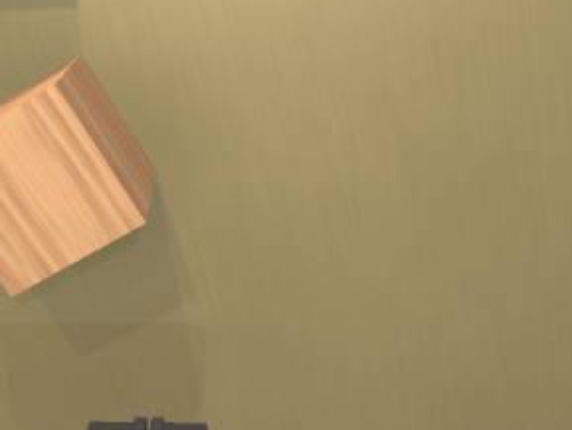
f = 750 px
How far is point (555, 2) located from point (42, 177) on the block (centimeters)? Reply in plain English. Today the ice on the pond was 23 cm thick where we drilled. Straight line: 16.9 cm.
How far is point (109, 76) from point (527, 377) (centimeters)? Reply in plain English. They're about 19.1 cm apart.
